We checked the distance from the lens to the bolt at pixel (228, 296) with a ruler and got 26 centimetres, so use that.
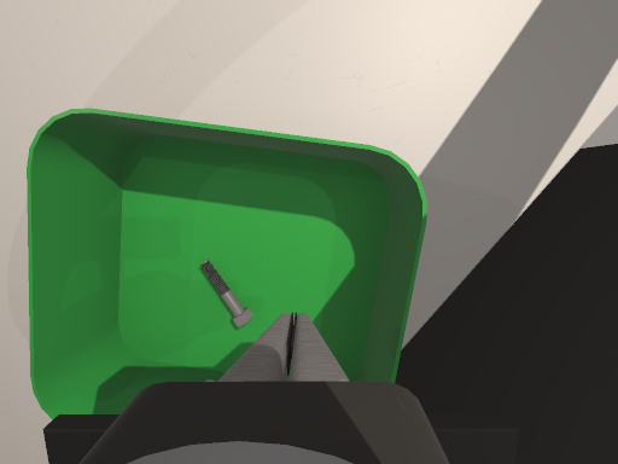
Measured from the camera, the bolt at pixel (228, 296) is 26 centimetres away.
